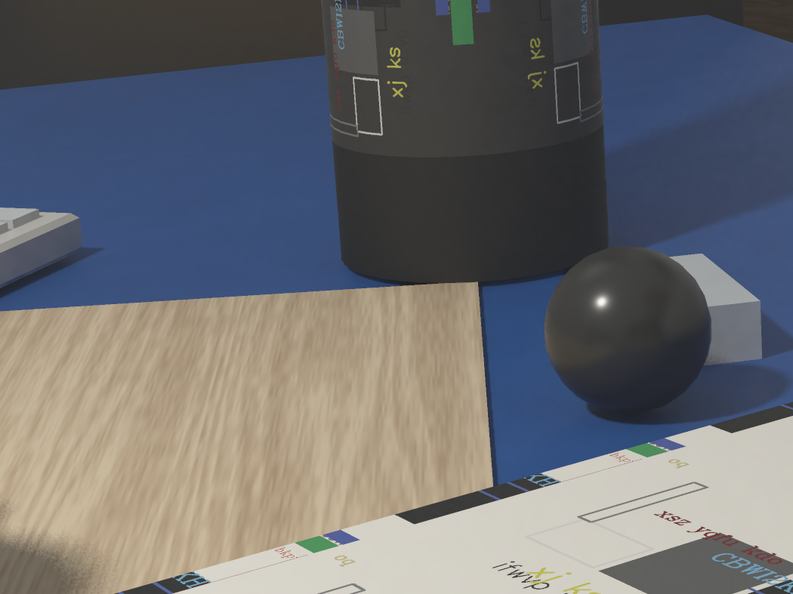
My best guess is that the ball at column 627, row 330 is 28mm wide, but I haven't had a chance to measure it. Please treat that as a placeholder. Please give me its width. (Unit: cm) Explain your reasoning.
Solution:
Distance from the camera ≈ 60.4 cm
Edge pixels: (548, 354), (707, 305)
Size in pixels = sqrt((707 - 548)^2 + (354 - 305)^2) = 166 px
Focal length ≈ 2400 px
Real size = distance from the camera * size in pixels / focal length = 60.4 * 166 / 2400 = 4.2 cm
